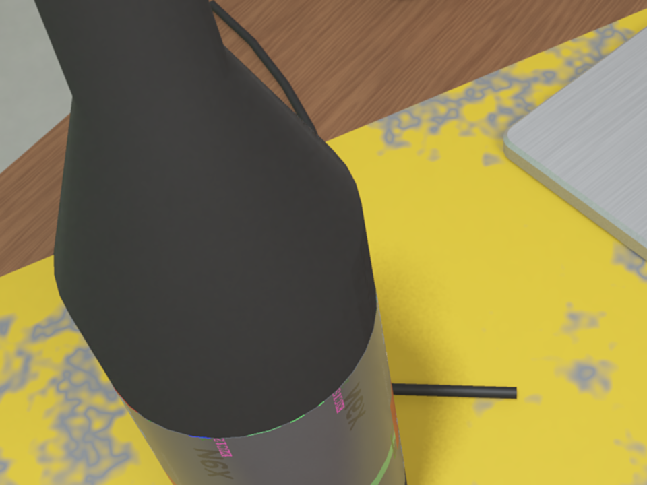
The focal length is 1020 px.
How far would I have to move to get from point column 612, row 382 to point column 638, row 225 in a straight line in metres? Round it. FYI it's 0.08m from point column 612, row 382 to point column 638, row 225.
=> 0.08
